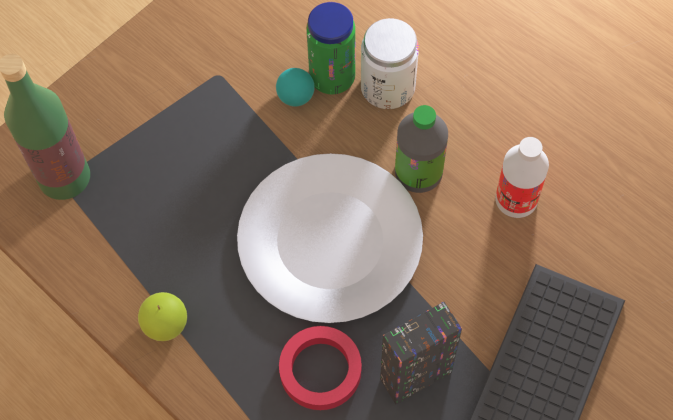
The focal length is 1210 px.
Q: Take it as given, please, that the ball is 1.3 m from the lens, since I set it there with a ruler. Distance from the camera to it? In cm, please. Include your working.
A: Distance ≈ 130.0 cm (from the question)
There's nothing to calculate: the depth is 130.0 cm.
